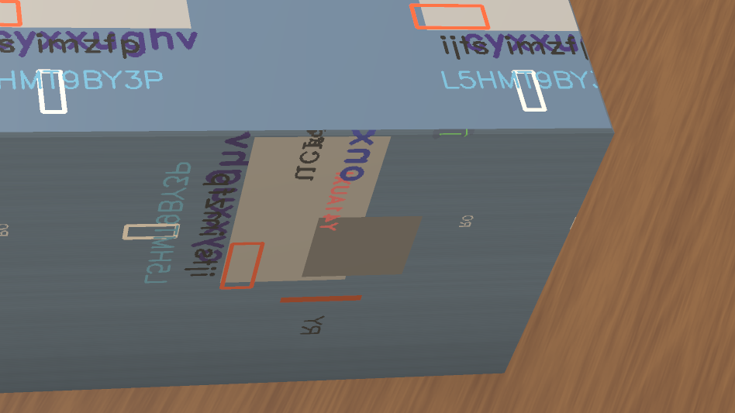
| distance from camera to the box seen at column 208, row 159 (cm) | 40.4 |
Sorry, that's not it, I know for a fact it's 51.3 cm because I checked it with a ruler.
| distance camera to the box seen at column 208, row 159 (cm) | 51.3 |
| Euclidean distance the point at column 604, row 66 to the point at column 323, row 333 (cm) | 19.6 |
